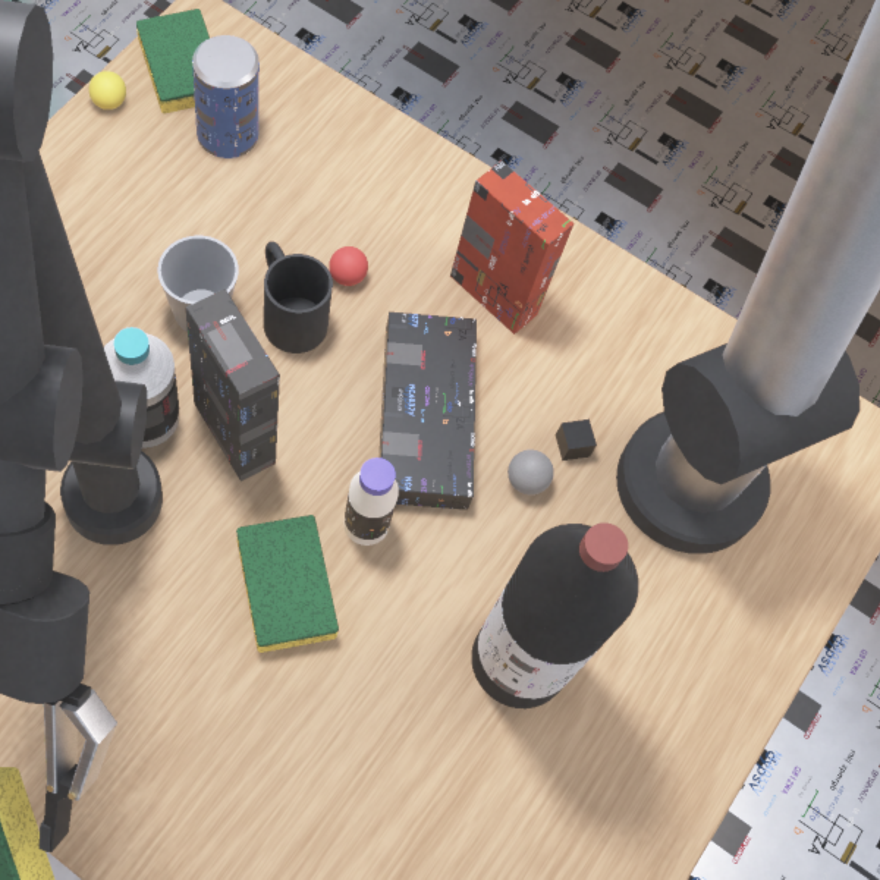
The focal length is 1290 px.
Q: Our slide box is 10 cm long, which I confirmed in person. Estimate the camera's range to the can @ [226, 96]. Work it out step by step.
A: True span ≈ 12.8 cm
Edge pixels: (225, 35), (225, 157)
Span in the image = 157 − 35 = 122 px
Depth = focal length × true span ÷ span in the image = 1290 × 12.8 ÷ 122 = 135.3 cm
